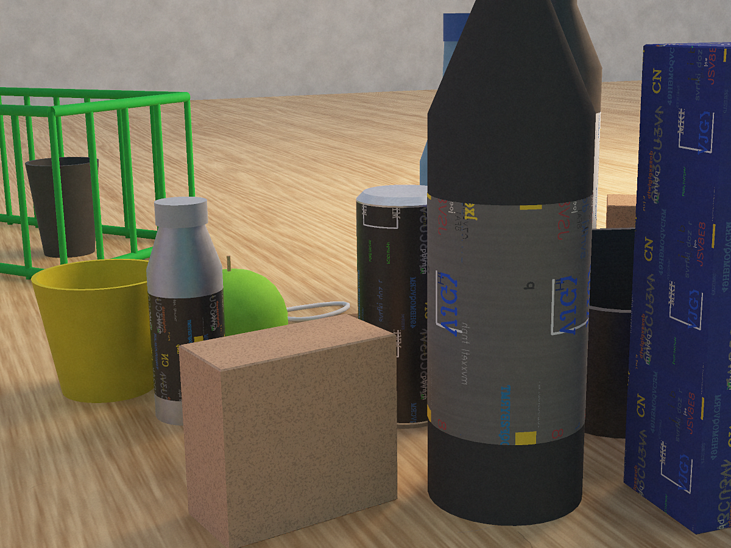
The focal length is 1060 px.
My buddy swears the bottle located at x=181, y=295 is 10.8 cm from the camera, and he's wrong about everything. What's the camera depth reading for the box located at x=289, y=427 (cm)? about 47.4 cm
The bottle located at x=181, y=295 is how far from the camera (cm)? about 59.8 cm
